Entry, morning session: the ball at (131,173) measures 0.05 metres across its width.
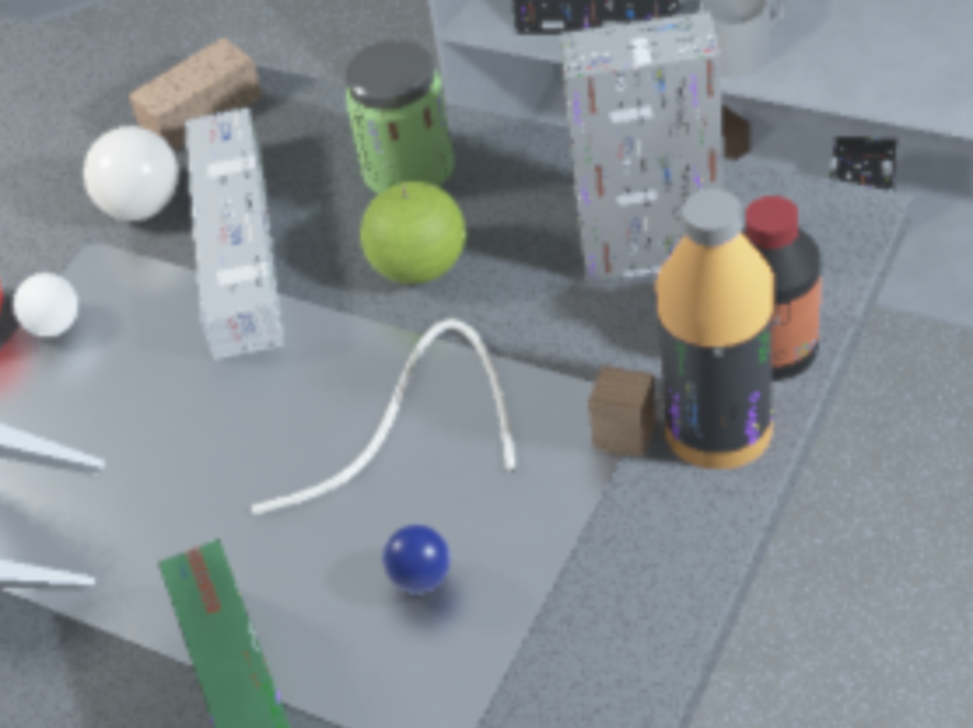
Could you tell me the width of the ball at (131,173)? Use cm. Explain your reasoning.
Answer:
True span ~ 5.0 cm (as stated)
No estimate is needed, so the answer is 5.0 cm.
